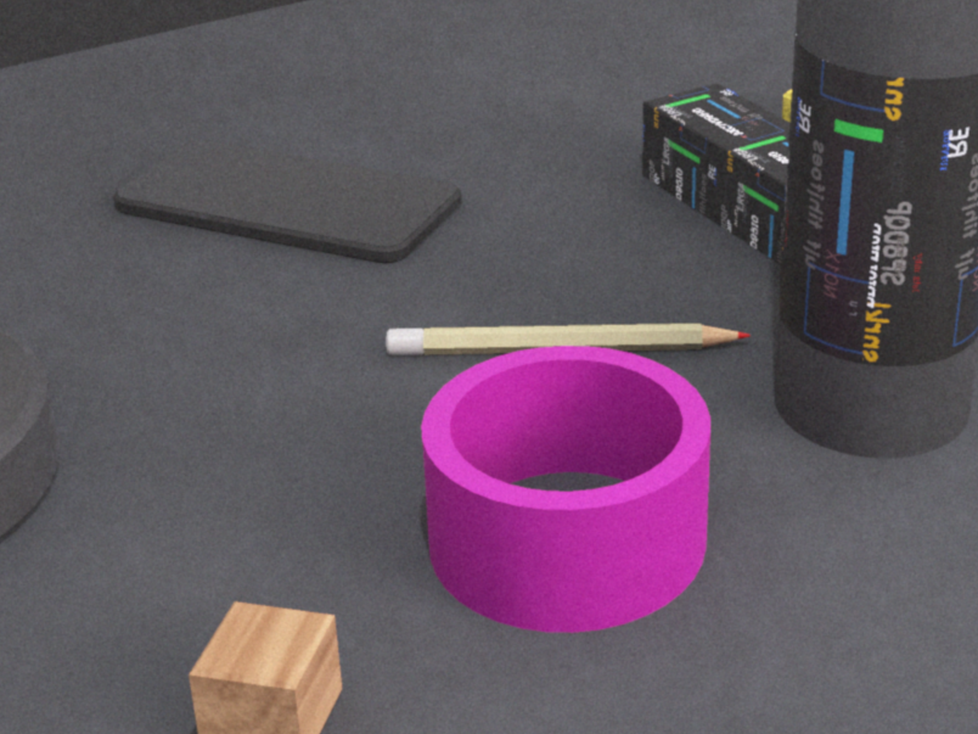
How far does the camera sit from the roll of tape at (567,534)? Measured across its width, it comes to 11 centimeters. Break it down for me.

Real size ≈ 11.0 cm, as given
Endpoints: (426, 489), (707, 489)
Size in pixels = 707 − 426 = 281 px
Focal length ≈ 1610 px
Distance = focal length × real size ÷ size in pixels = 1610 × 11.0 ÷ 281 = 63.0 cm
